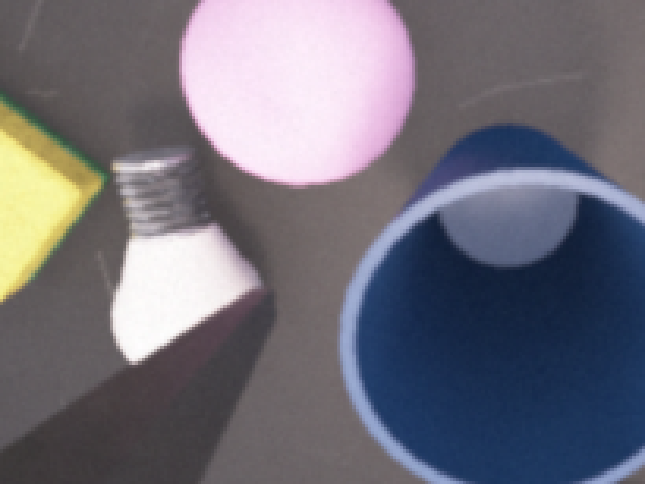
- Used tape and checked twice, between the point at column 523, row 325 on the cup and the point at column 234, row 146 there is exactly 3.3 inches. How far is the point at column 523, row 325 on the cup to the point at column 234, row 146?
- It comes to 3.3 inches.
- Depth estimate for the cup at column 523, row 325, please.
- Depth: 7.1 inches.
